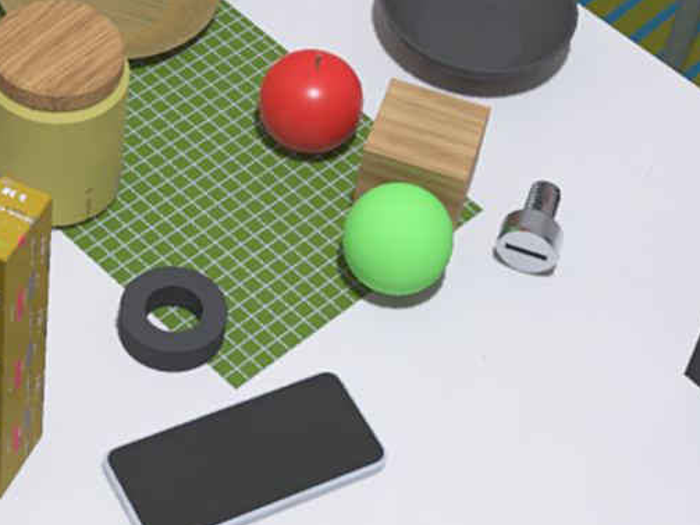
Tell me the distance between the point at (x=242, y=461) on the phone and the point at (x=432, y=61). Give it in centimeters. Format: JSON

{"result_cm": 31.2}

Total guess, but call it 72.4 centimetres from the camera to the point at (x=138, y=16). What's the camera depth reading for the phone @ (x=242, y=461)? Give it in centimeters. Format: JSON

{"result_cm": 114.8}

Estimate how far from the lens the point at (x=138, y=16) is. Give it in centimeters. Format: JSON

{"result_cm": 135.4}

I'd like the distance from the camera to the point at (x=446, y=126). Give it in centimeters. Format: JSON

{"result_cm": 124.8}

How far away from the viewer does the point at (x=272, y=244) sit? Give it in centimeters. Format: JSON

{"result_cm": 125.5}

